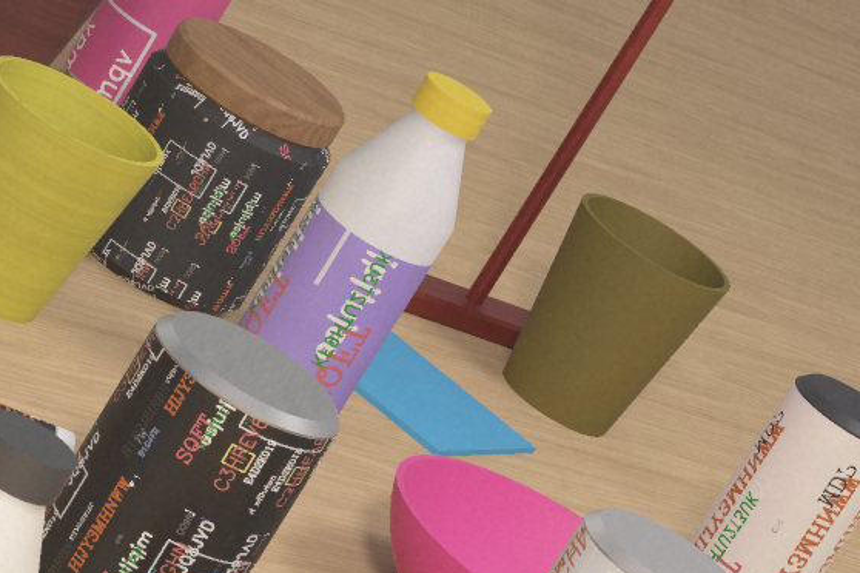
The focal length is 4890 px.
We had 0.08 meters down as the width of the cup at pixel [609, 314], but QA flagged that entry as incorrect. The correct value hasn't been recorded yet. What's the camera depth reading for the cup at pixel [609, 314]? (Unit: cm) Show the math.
Real size ≈ 6.7 cm
Opposite edges: (544, 279), (666, 360)
Apparent size = √((666 − 544)² + (360 − 279)²) = 146 px
Distance = focal length × real size / apparent size = 4890 × 6.7 / 146 = 224.4 cm
